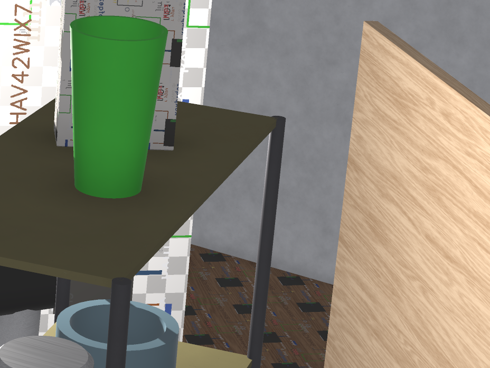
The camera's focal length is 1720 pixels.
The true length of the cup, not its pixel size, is 12.4 cm.
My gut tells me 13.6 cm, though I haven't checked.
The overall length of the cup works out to 12.4 cm.
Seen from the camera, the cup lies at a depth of 113.1 cm.
